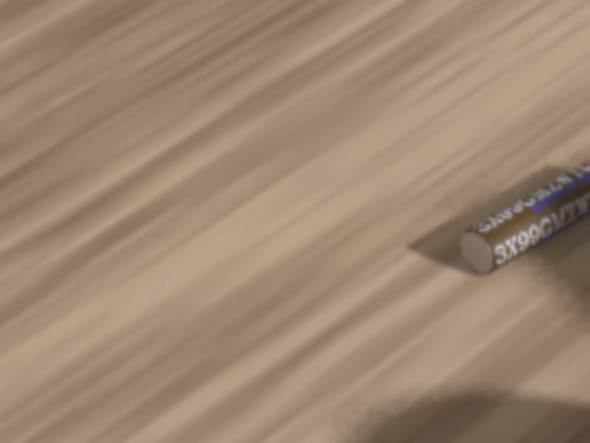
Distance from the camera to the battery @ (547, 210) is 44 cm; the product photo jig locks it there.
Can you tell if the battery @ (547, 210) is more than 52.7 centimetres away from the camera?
no
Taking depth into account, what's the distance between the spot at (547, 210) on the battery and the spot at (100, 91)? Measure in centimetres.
9.4
